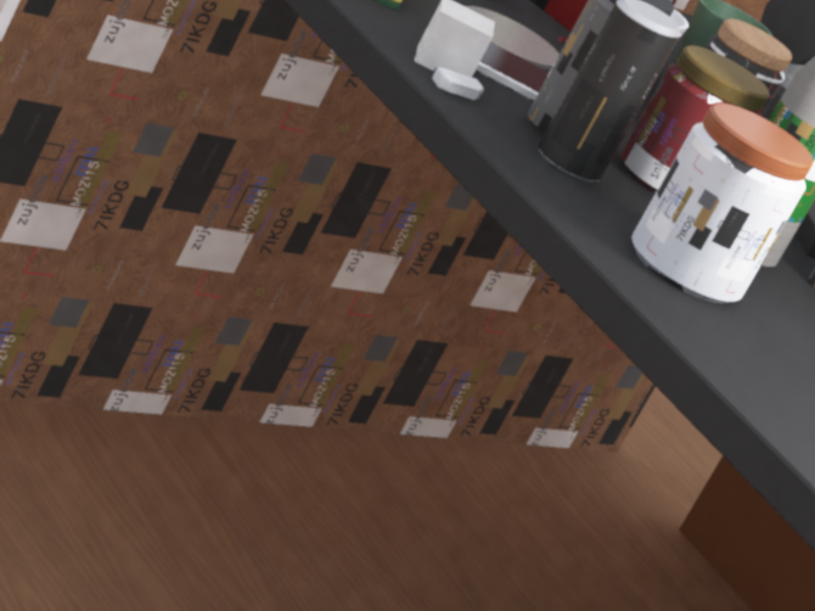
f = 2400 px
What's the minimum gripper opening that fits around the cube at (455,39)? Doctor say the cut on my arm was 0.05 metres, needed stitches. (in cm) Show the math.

Distance ≈ 183.4 cm
Edges: (427, 27), (482, 55)
Apparent size = √((482 − 427)² + (55 − 27)²) = 62 px
Actual size = distance × apparent size ÷ focal length = 183.4 × 62 ÷ 2400 = 4.7 cm
